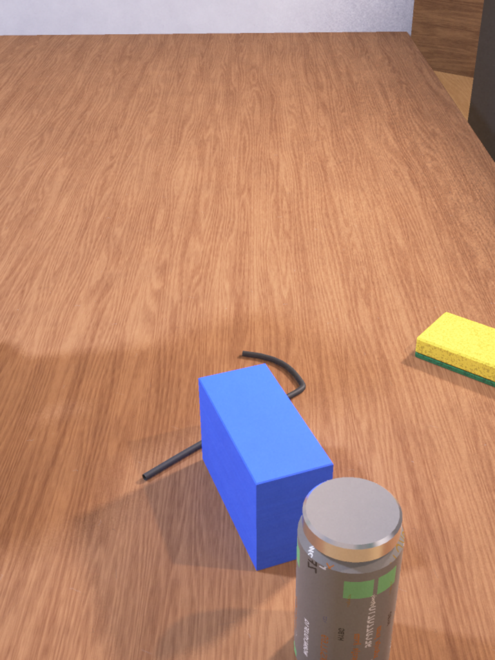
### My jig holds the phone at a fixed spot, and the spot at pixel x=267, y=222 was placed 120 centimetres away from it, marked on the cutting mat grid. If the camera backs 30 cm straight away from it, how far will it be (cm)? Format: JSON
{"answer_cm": 150}

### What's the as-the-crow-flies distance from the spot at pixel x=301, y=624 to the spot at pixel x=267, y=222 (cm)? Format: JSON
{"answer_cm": 73.9}

